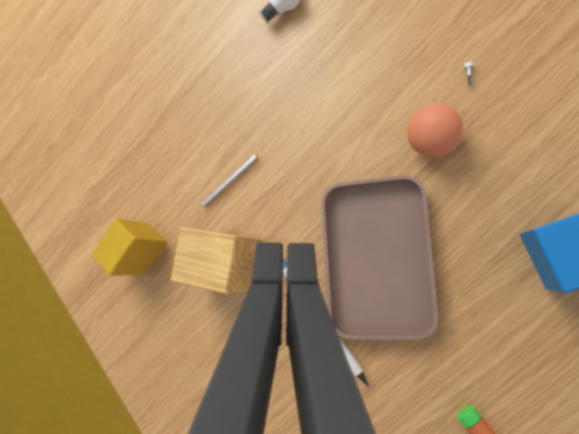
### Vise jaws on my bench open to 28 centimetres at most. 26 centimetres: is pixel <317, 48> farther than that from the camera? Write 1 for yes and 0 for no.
1

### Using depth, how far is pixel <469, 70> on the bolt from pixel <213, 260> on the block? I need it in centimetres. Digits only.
25

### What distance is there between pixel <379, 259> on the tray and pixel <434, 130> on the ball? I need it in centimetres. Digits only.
11

